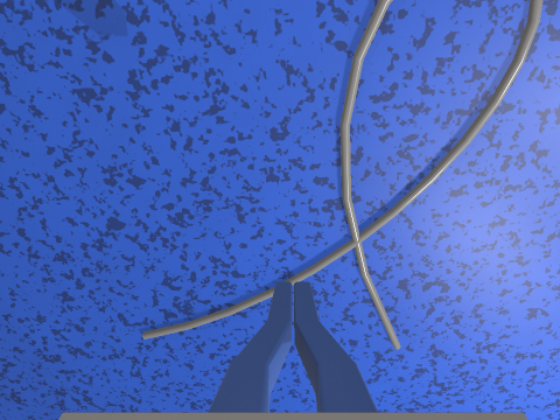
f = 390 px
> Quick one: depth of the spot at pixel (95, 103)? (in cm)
~21.8cm
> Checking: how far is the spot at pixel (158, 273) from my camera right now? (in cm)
~27.4cm
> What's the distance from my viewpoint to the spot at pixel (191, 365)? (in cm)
~31.9cm
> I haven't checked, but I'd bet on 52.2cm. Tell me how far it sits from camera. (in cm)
~31.9cm
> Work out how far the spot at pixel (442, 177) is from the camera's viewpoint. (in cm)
~23.2cm
